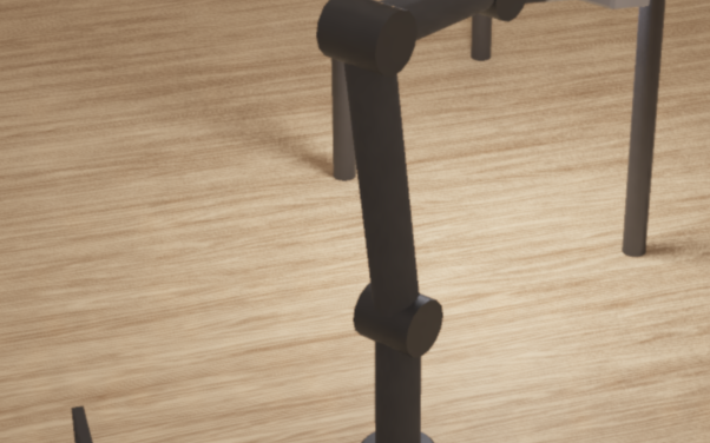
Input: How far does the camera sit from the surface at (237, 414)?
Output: 6.8 feet
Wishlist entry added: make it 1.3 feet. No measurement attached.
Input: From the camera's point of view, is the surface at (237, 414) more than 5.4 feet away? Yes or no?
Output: Yes
